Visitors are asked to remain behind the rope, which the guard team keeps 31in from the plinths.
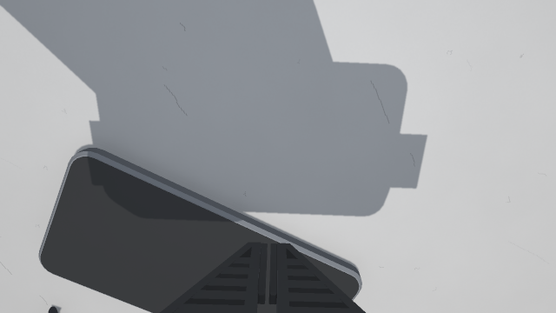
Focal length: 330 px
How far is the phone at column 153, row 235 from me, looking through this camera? The camera is 6.3in from the phone at column 153, row 235.
